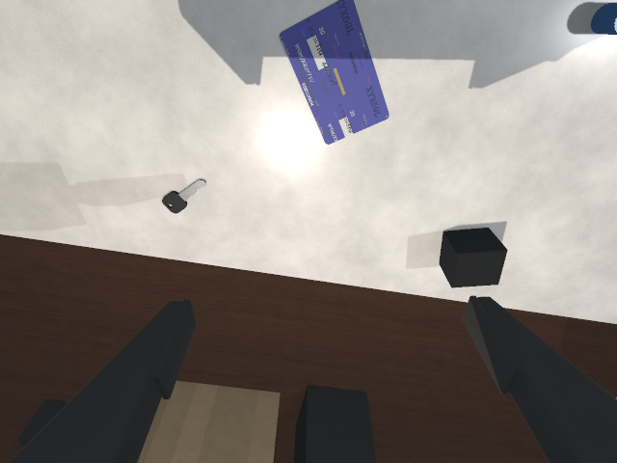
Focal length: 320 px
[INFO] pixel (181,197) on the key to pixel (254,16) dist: 156 mm
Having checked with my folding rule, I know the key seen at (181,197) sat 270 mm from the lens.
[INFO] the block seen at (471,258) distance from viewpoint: 257 mm
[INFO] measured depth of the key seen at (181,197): 270 mm
